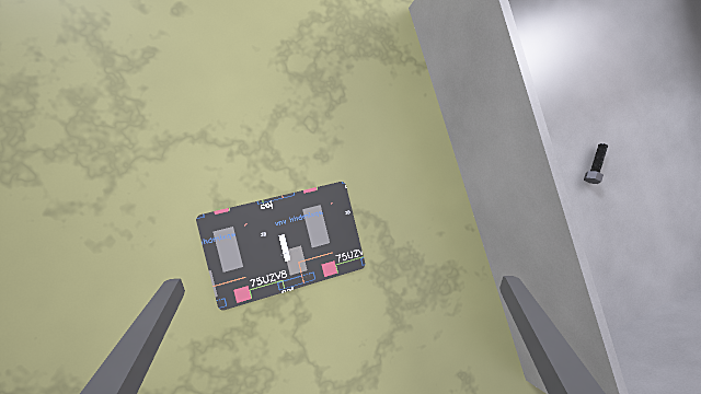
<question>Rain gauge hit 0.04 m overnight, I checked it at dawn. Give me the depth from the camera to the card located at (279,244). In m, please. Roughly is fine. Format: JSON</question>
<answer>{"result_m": 0.2}</answer>
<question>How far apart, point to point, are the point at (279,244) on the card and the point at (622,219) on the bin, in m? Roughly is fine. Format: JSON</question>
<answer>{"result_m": 0.24}</answer>
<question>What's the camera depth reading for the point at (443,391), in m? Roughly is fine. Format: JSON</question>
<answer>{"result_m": 0.22}</answer>
